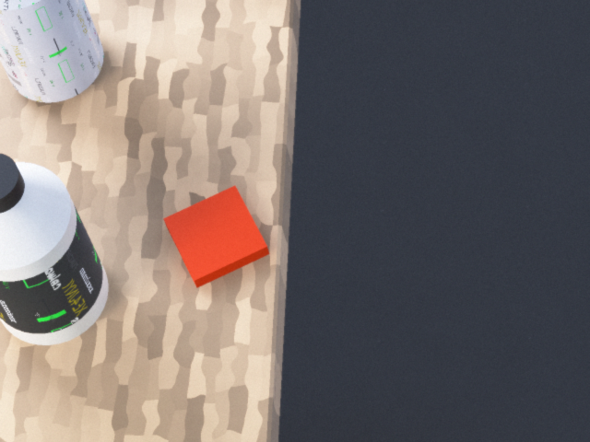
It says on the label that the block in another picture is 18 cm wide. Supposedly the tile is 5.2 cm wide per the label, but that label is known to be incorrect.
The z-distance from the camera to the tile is 114.1 cm.
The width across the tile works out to 4.6 cm.
